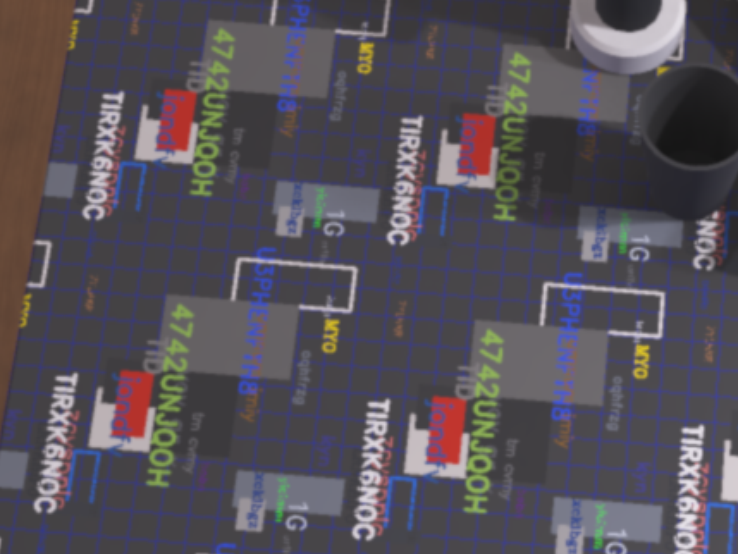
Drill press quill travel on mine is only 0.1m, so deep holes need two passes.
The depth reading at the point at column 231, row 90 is 2.03m.
